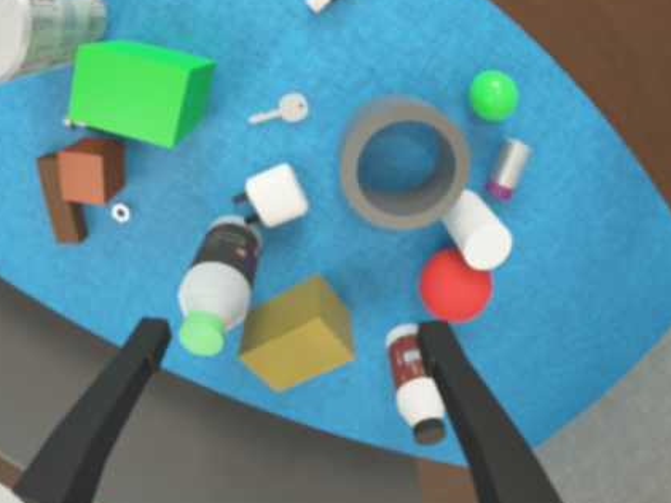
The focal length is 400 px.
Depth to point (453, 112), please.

0.309 m

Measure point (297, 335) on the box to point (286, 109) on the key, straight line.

0.189 m

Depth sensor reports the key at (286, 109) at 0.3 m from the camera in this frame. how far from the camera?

0.3 m

